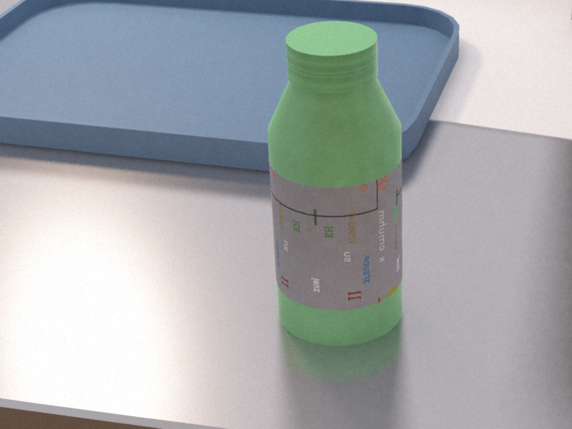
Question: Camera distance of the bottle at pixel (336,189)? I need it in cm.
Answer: 41.4

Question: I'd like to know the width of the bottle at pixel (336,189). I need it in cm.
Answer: 4.4

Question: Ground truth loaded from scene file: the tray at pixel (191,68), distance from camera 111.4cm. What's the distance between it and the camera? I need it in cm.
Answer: 111.4

